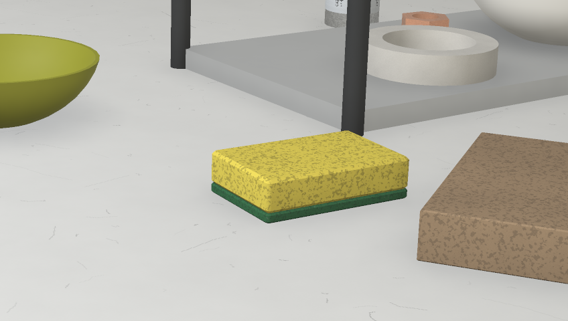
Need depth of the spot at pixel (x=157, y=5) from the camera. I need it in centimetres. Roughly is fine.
143
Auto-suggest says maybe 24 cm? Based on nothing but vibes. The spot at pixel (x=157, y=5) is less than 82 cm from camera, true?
no
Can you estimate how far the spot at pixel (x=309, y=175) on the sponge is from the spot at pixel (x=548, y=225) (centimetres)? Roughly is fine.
15
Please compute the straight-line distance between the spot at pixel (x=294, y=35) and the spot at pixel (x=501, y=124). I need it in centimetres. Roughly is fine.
26
